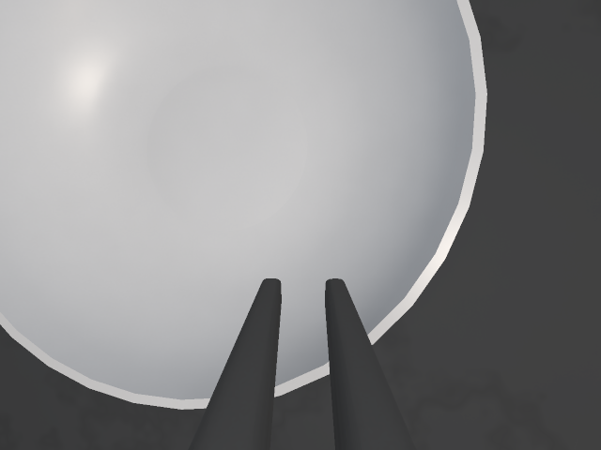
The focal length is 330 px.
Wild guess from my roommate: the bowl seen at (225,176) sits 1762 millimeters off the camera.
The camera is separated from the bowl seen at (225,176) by 146 millimeters.
